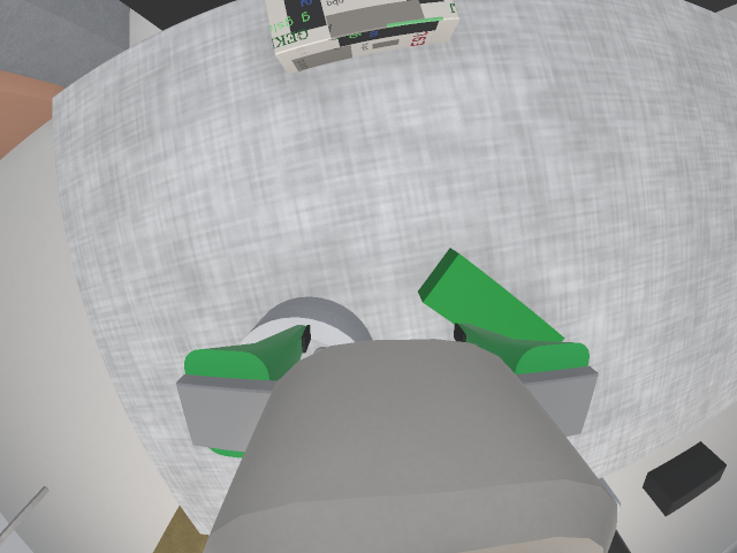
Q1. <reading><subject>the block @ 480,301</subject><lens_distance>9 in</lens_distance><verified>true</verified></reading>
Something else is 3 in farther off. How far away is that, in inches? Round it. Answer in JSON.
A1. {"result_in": 12}

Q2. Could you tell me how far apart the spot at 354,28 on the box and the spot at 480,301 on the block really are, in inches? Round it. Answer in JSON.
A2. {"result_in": 8}

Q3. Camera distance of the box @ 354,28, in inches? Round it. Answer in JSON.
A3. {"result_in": 7}

